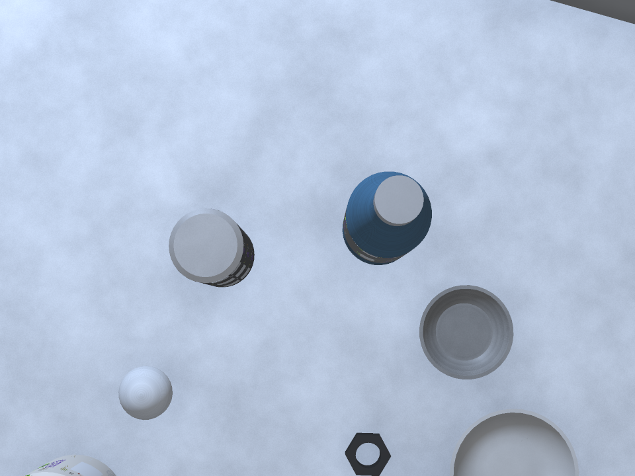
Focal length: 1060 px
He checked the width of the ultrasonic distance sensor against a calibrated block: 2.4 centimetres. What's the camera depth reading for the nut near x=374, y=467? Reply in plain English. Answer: The camera depth at the nut near x=374, y=467 is 84.9 centimetres.
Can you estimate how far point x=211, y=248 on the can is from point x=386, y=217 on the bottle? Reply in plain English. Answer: The vector from point x=386, y=217 on the bottle to point x=211, y=248 on the can has a length of 15.3 centimetres.
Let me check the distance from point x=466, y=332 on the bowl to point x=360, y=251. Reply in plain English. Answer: The 3D distance between point x=466, y=332 on the bowl and point x=360, y=251 comes to 14 centimetres.
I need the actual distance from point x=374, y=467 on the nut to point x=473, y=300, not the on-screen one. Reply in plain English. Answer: The vector from point x=374, y=467 on the nut to point x=473, y=300 has a length of 15.7 centimetres.
